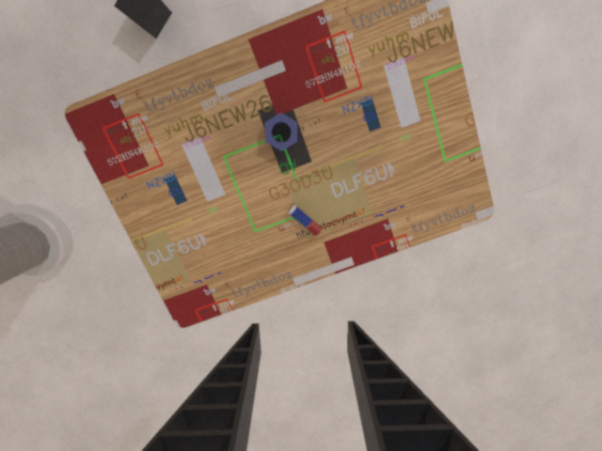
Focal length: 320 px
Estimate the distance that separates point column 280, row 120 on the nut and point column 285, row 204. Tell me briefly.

approx 10.7 centimeters

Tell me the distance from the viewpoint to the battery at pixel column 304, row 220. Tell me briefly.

Depth: 42 centimeters.

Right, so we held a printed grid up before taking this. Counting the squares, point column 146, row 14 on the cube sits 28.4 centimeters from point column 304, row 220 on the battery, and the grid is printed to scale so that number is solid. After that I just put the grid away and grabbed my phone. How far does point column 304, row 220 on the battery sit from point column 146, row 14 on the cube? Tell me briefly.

No need to estimate: it's 28.4 centimeters.

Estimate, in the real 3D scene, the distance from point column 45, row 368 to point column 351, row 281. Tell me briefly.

It comes to 47 centimeters.

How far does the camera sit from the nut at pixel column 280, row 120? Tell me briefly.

The camera is 38.3 centimeters from the nut at pixel column 280, row 120.

